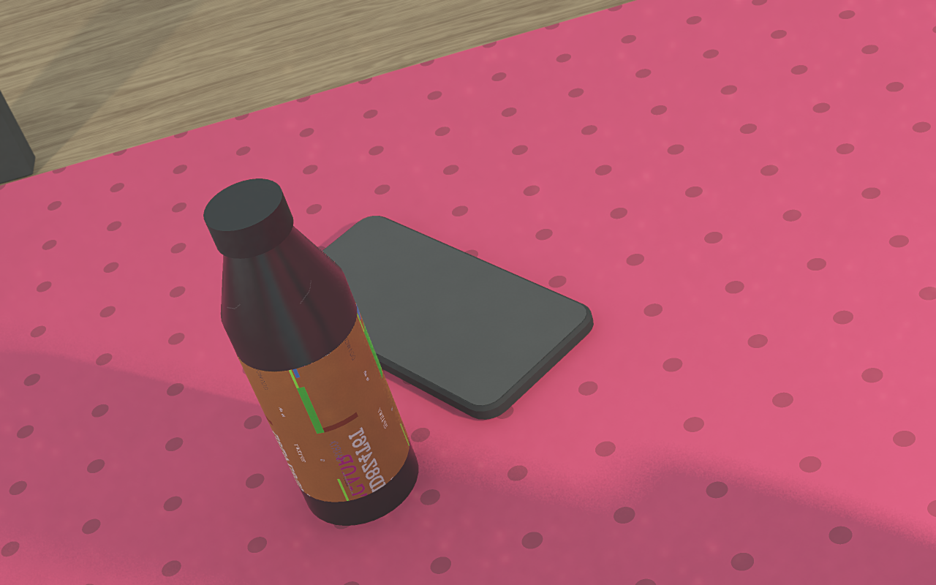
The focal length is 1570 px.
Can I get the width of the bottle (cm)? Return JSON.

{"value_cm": 4.8}

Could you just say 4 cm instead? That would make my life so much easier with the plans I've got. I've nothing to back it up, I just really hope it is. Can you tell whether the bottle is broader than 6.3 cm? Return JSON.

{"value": false}

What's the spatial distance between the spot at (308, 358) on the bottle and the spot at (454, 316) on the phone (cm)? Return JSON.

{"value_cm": 14}

